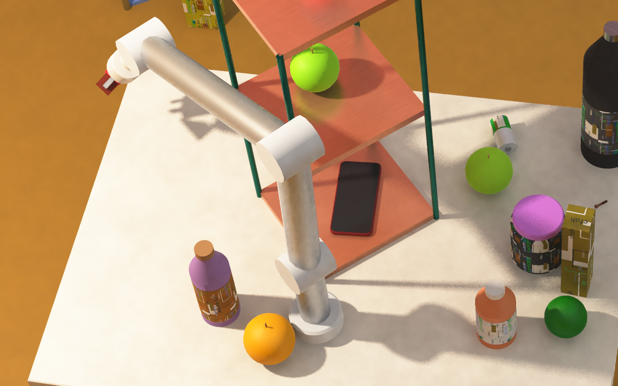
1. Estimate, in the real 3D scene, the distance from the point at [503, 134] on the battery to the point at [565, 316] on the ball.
0.39 metres
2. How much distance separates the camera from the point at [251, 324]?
Maybe 2.8 metres.
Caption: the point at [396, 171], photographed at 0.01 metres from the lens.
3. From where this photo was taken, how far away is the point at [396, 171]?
I think there's been a mix-up: it looks like 3 metres, not 0.01 metres.
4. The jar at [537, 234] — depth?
Close to 2.79 metres.
